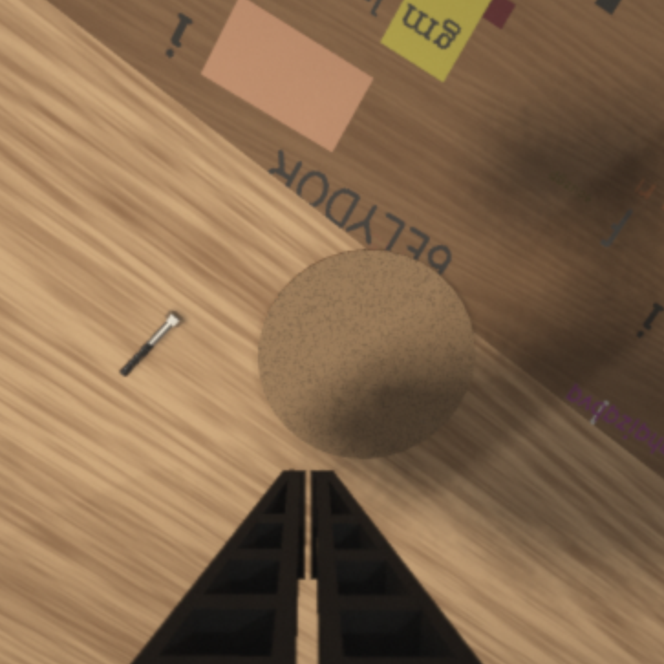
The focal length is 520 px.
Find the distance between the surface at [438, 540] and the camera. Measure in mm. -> 241 mm
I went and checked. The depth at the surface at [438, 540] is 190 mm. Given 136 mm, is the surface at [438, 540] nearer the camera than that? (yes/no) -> no
